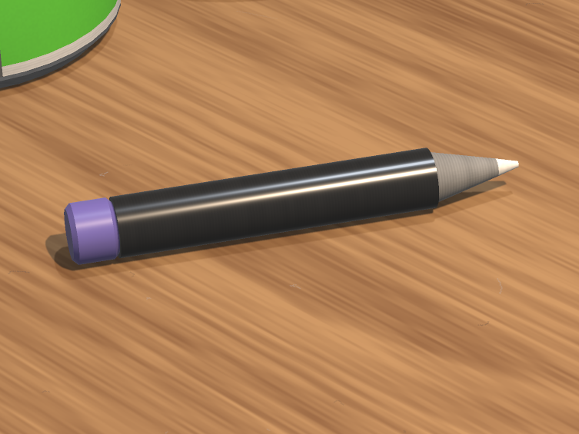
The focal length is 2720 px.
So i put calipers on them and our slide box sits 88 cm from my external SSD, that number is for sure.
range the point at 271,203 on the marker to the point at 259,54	8 cm
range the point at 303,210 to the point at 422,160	2.6 cm
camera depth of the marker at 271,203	53.6 cm
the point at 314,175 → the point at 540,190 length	4.9 cm
